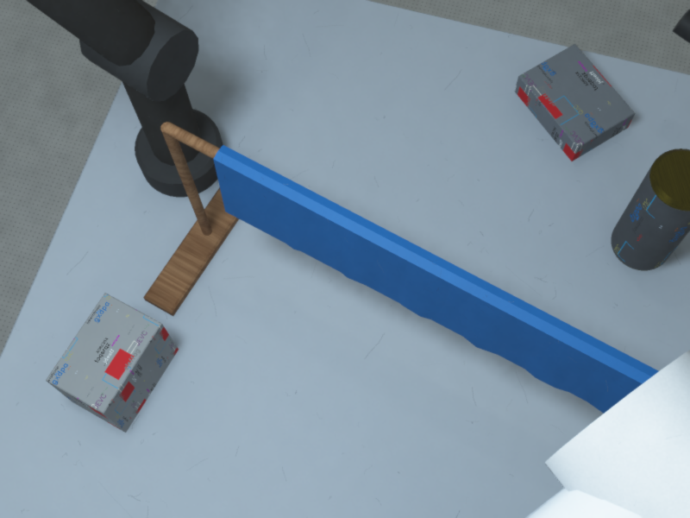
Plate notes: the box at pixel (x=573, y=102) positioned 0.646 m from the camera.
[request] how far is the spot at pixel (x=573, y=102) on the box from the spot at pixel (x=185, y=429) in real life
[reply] 0.336 m
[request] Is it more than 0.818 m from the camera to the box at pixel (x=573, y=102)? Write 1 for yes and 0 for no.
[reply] 0
